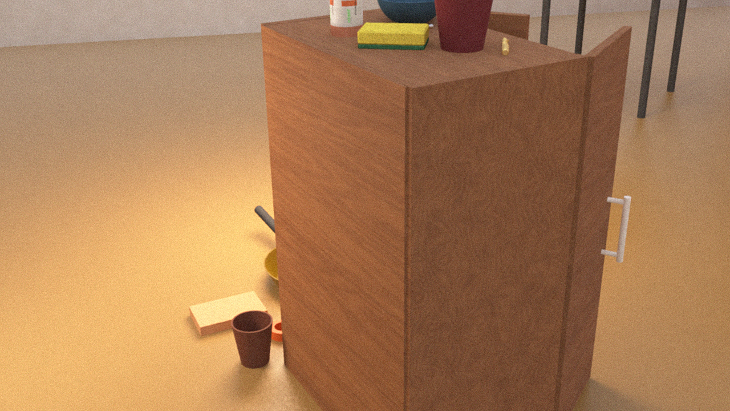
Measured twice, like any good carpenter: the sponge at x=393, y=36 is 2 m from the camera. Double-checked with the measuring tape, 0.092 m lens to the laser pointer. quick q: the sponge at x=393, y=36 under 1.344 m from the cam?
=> No.
